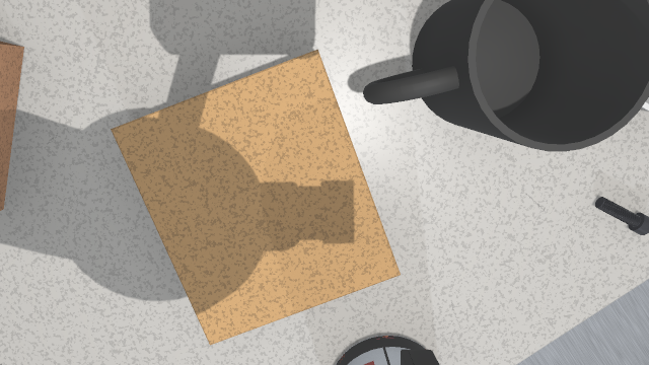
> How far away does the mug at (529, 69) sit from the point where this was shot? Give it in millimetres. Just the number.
310
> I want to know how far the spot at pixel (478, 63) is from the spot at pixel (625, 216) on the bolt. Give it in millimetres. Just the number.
131
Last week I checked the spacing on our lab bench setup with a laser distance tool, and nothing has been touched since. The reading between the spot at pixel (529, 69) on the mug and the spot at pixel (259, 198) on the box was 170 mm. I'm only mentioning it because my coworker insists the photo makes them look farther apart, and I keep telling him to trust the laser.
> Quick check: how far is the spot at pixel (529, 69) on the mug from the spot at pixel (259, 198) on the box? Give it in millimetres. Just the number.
170
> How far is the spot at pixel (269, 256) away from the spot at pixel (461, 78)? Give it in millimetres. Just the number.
138
